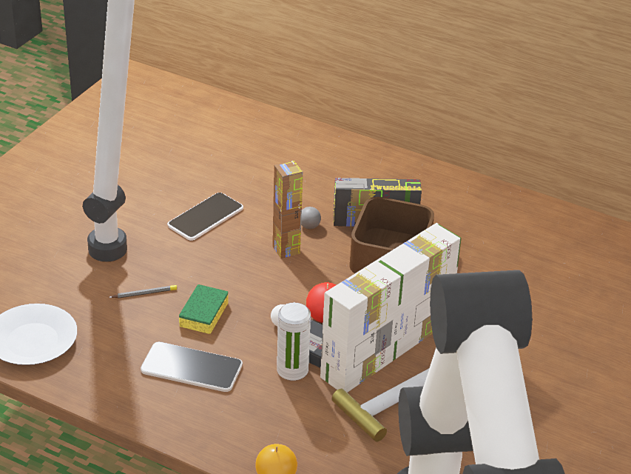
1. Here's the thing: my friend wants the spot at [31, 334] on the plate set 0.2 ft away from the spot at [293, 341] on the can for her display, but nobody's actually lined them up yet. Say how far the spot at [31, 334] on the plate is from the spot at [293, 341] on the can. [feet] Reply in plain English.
As the crow flies, the spot at [31, 334] on the plate to the spot at [293, 341] on the can is 1.5 ft.
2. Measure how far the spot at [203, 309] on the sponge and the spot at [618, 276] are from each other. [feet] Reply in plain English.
From the spot at [203, 309] on the sponge to the spot at [618, 276] it is 2.5 ft.
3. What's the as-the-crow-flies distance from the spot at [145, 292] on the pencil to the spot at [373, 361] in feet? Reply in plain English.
The vector from the spot at [145, 292] on the pencil to the spot at [373, 361] has a length of 1.5 ft.
